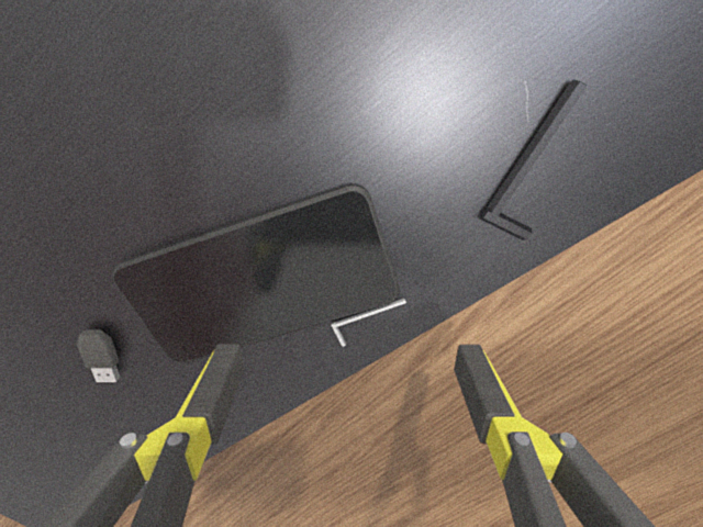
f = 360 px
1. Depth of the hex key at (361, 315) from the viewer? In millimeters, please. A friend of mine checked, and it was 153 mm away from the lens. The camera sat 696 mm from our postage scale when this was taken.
153 mm
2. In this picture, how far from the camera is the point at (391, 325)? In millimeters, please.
about 158 mm
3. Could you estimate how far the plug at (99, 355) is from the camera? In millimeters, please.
about 156 mm
